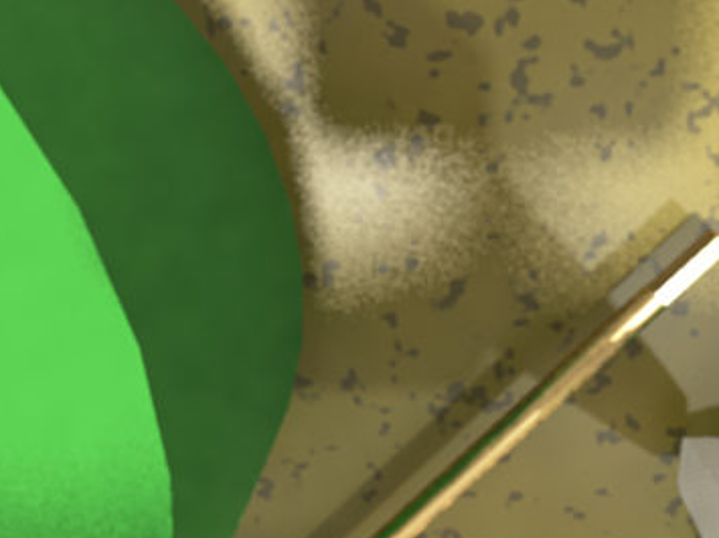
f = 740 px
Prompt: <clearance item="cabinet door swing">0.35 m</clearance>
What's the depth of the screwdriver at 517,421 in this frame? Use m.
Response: Approximately 0.089 m.

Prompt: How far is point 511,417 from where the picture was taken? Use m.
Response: Approximately 0.09 m.

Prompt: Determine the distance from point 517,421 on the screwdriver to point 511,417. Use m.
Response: Approximately 0.001 m.

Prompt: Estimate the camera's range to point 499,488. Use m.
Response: Approximately 0.102 m.

